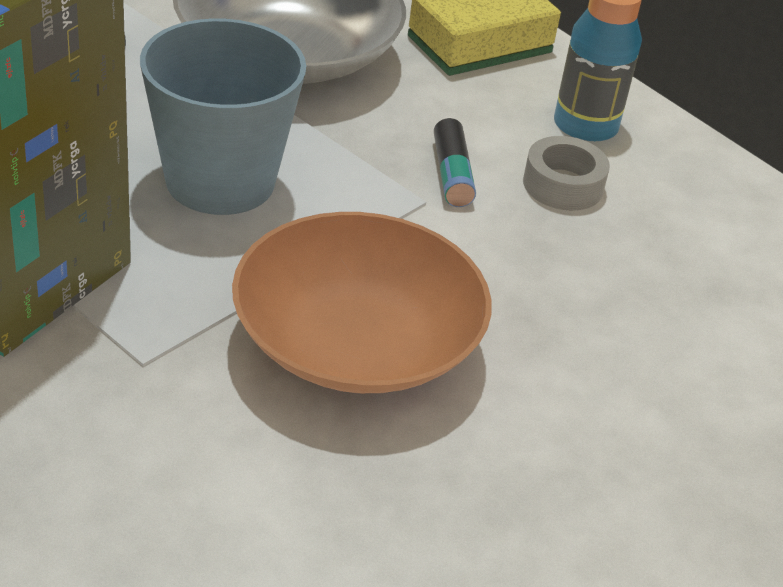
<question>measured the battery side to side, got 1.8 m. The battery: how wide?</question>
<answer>That 1.8 m doesn't fit this picture. I'd estimate 1.8 cm.</answer>
